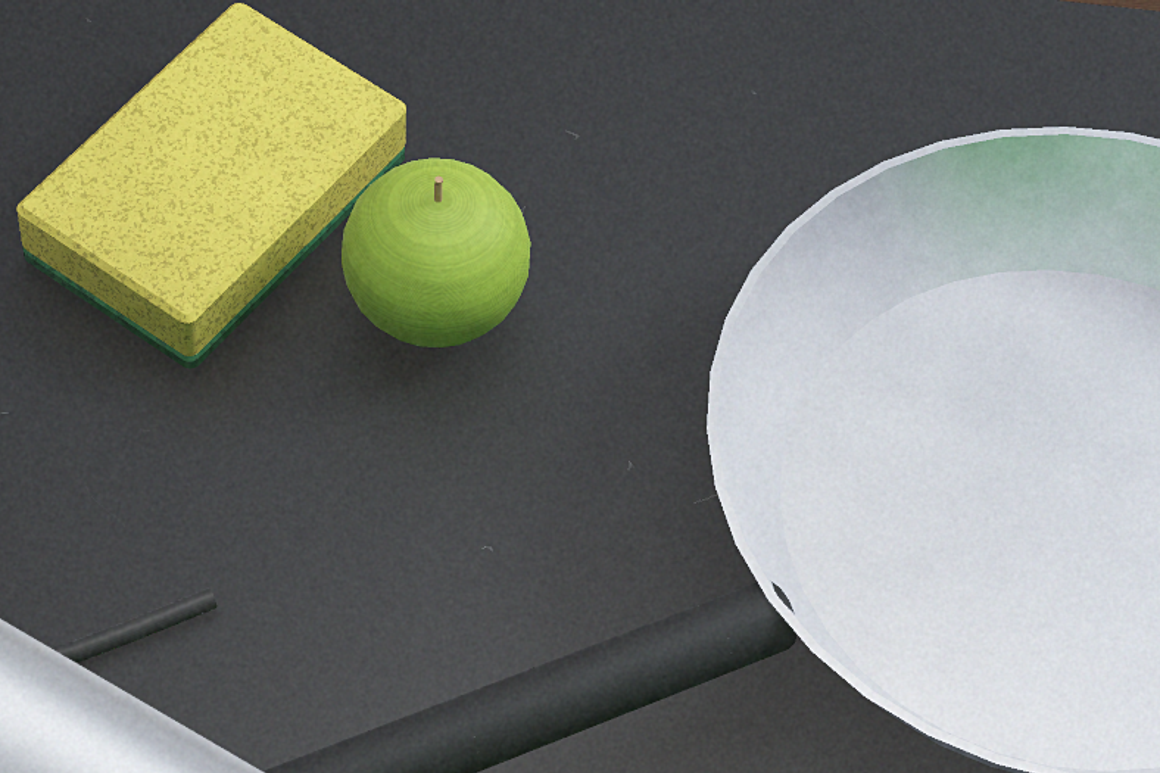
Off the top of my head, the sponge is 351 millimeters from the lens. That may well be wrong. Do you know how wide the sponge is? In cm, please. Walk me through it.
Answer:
Distance ≈ 103.7 cm
Opposite edges: (132, 99), (298, 265)
Span in the image = √((298 - 132)² + (265 - 99)²) = 235 px
Focal length ≈ 3170 px
Physical span = distance × span in the image / focal length = 103.7 × 235 / 3170 = 7.7 cm
